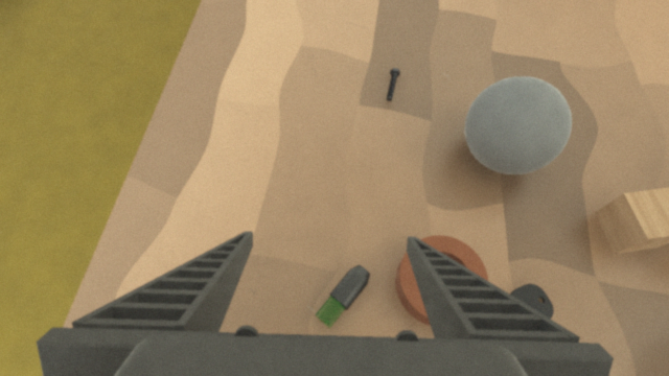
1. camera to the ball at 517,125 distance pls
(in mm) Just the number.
238
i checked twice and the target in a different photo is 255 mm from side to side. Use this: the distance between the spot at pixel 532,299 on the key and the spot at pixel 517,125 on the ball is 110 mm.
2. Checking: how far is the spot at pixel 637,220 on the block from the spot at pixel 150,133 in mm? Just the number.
345
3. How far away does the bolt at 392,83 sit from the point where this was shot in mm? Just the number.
321
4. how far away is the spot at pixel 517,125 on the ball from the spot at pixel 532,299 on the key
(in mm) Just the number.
110
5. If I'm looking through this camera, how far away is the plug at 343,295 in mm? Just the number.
238
